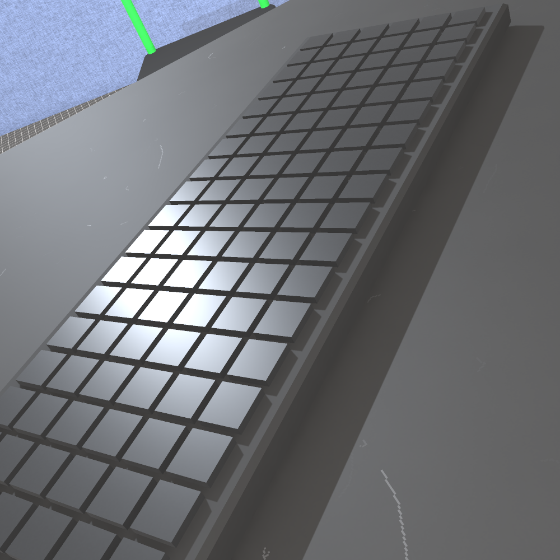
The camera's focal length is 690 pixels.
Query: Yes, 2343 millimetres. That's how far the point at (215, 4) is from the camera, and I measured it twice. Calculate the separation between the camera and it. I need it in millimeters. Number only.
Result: 2343
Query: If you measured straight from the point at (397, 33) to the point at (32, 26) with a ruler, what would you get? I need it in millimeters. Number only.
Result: 2403
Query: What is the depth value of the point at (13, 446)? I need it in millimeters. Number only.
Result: 173
